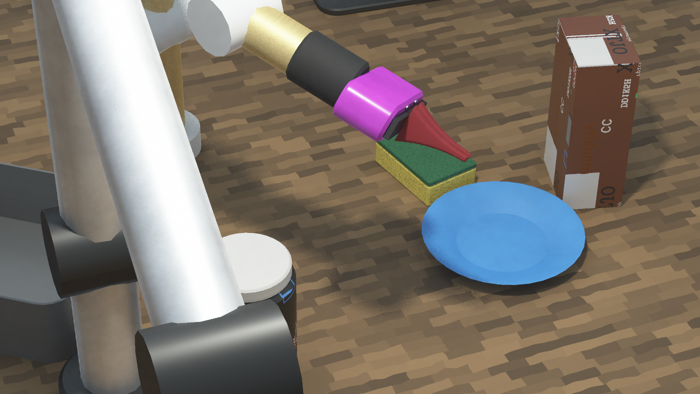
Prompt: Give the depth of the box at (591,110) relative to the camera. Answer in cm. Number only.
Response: 166.4

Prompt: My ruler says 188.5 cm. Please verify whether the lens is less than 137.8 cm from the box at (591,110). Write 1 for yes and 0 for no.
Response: 0

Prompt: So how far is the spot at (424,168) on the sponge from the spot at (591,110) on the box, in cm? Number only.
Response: 21.9

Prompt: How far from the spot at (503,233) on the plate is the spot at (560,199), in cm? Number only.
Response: 8.5

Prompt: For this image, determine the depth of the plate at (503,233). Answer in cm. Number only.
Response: 193.1

